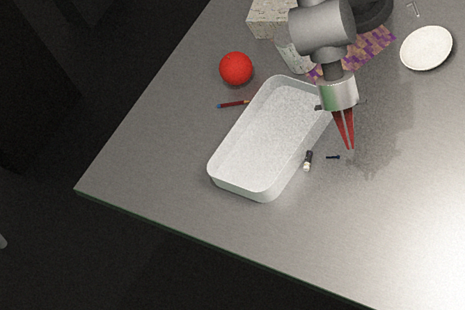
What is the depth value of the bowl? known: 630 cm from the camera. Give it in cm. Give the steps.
Depth = 630.0 cm (your figure)
There's nothing to calculate: the depth is 630.0 cm.
